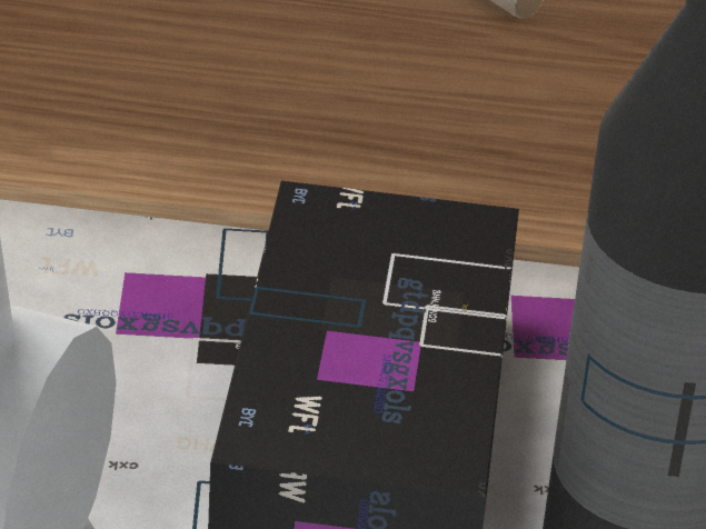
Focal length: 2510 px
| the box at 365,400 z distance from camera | 92.6 cm |
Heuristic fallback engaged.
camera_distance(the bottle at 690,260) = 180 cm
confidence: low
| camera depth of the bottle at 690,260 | 83.5 cm |
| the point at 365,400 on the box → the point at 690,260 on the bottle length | 15 cm |
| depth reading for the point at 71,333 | 81.7 cm |
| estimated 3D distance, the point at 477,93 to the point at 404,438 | 31.9 cm |
